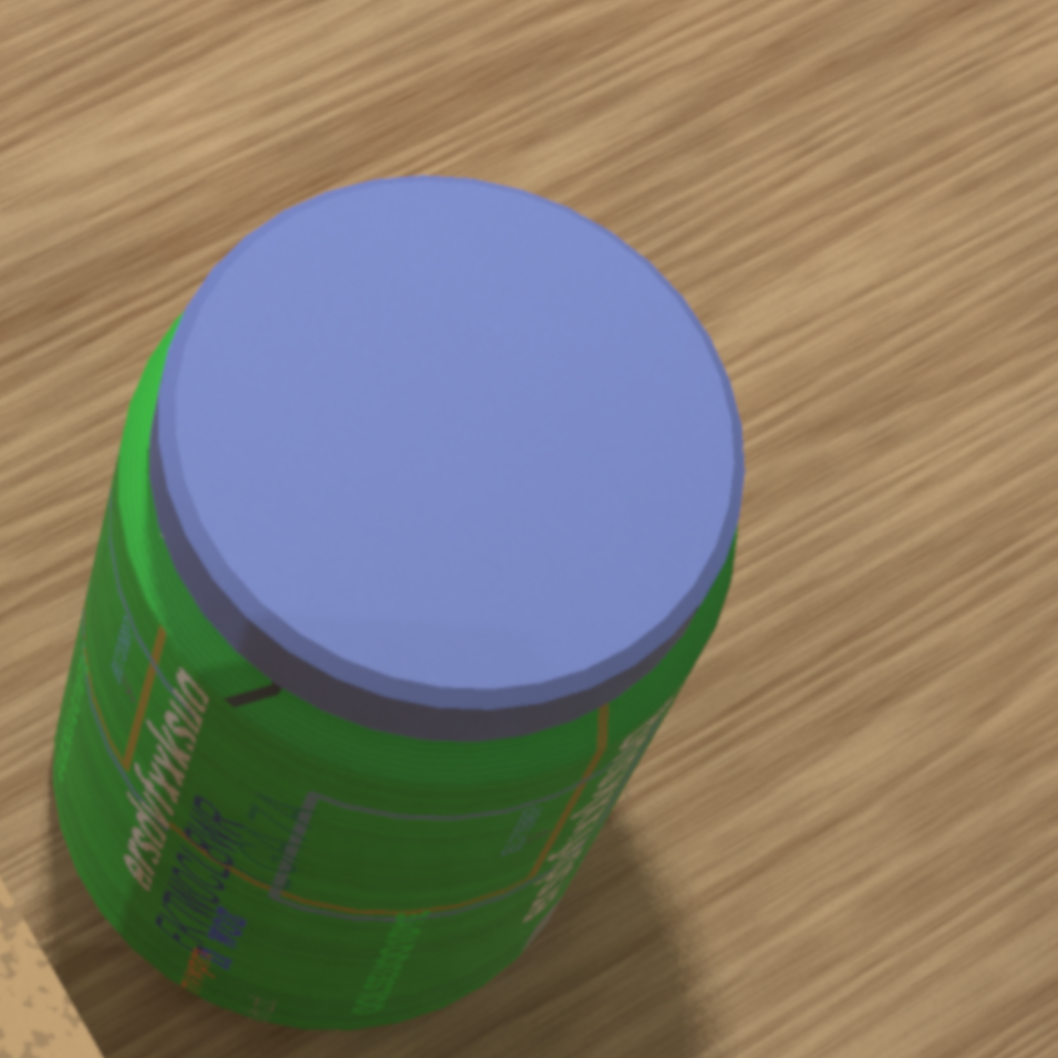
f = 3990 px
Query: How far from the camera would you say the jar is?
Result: Estimated at 51.1 cm.
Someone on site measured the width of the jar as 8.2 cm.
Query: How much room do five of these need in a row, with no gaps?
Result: That would be 41 cm.
